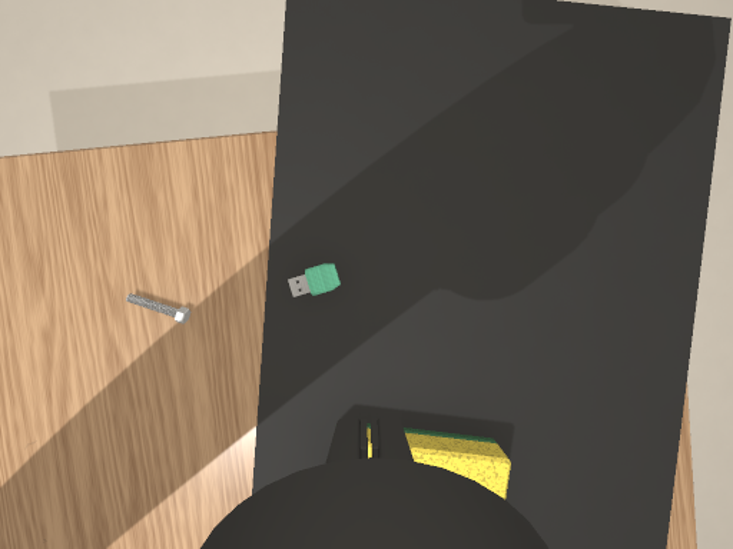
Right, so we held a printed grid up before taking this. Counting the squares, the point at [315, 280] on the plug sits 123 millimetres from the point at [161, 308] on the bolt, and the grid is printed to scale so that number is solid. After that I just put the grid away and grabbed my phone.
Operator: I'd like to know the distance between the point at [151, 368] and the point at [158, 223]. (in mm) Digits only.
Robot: 118
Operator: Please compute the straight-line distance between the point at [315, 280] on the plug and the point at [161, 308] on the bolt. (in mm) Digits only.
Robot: 123
